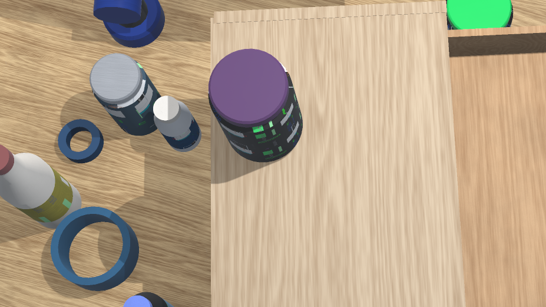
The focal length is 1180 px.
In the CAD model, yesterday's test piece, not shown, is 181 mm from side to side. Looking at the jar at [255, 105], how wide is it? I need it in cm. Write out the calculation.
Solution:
Distance from the camera: about 105.5 cm
Edge pixels: (216, 118), (294, 92)
Apparent span = sqrt((294 - 216)^2 + (118 - 92)^2) = 82 px
Real span = distance from the camera * apparent span / focal length = 105.5 * 82 / 1180 = 7.3 cm
